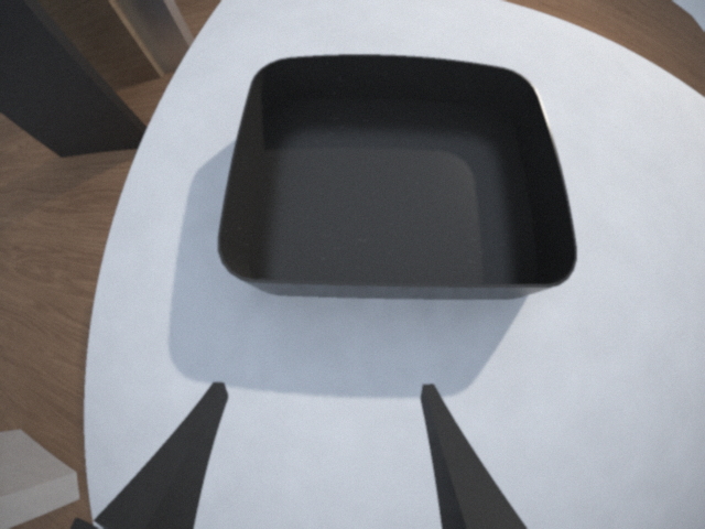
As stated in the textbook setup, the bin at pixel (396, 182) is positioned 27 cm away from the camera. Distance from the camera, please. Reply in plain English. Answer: The depth is 27 cm.
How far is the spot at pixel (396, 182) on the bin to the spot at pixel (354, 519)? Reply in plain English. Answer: I get 29.1 cm.
